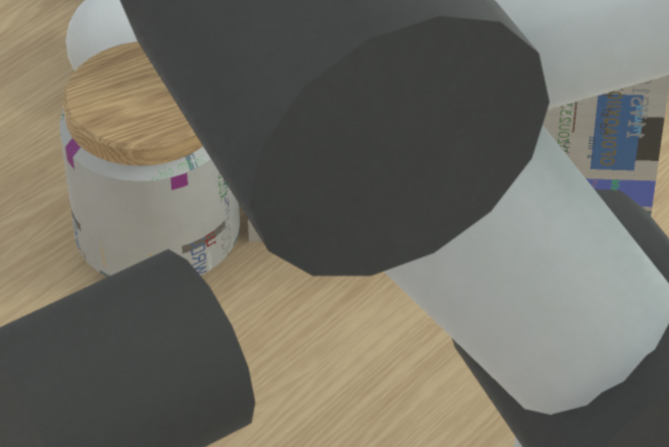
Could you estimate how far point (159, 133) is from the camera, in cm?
100.5
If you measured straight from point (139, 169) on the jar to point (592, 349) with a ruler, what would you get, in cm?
36
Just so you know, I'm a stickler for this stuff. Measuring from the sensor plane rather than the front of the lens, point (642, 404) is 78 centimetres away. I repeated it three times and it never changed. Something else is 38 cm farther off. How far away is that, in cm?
116
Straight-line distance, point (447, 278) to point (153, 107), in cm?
42.1
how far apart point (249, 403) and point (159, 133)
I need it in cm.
51.1
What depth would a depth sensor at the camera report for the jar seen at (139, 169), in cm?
109.1
